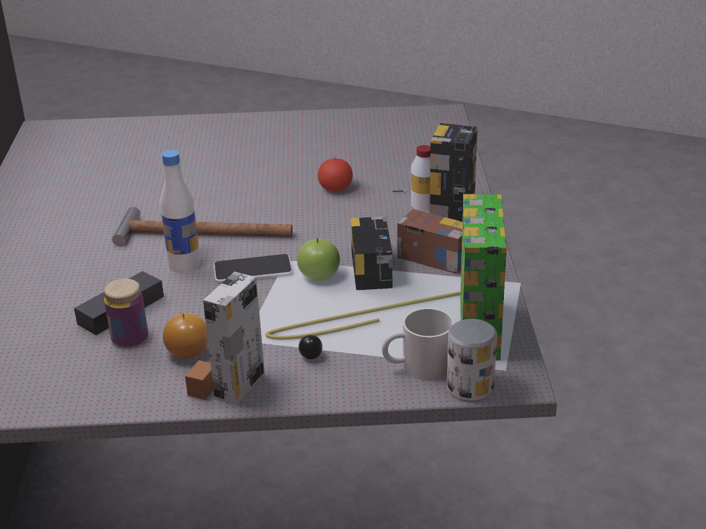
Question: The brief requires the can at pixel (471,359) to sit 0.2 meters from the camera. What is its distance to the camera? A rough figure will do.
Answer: roughly 1.6 meters

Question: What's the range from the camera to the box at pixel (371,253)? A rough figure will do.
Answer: roughly 1.9 meters

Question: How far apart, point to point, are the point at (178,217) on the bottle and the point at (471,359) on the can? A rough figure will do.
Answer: roughly 0.6 meters

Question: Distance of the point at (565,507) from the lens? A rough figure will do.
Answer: roughly 2.4 meters

